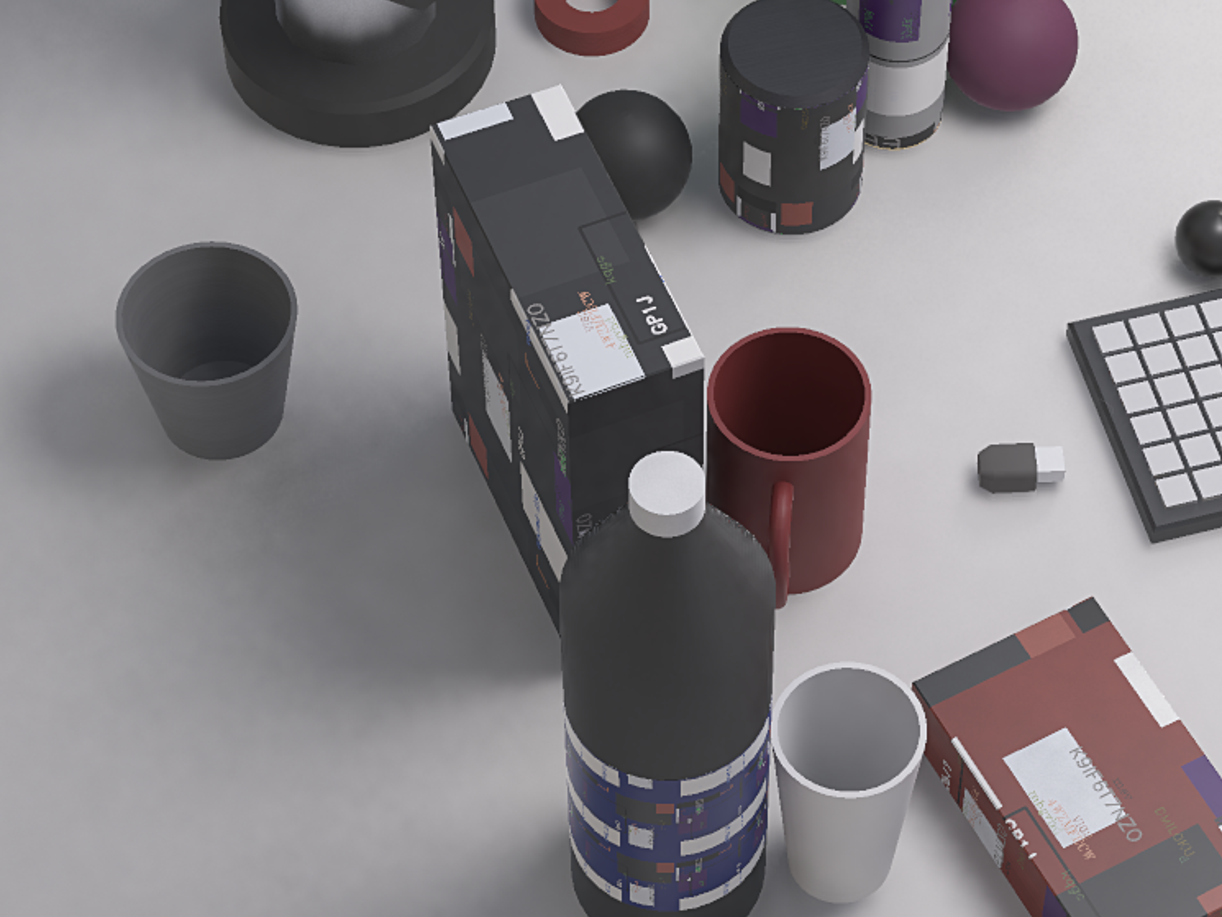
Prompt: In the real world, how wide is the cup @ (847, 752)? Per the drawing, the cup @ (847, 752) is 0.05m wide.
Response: 0.05m.

